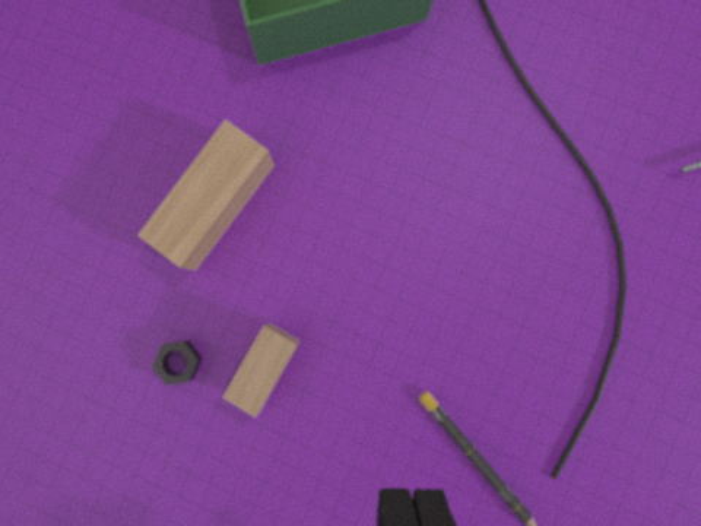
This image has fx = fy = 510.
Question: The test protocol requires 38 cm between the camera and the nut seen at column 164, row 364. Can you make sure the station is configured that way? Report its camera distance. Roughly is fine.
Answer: I'd estimate 32 cm.

